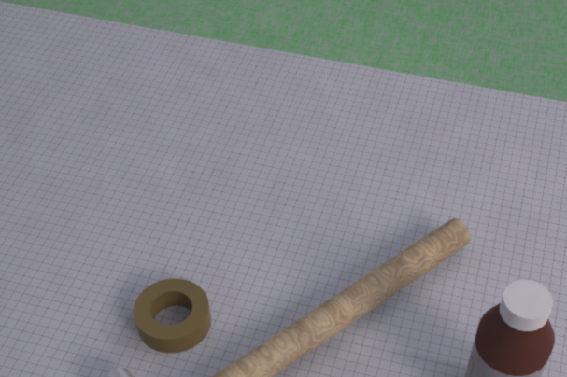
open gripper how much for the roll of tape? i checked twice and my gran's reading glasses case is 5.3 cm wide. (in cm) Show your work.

Distance from the camera ≈ 63.3 cm
Edges: (135, 321), (209, 309)
Apparent span = √((209 - 135)² + (321 - 309)²) = 75 px
Focal length ≈ 840 px
Actual span = distance from the camera · apparent span / focal length = 63.3 · 75 / 840 = 5.7 cm
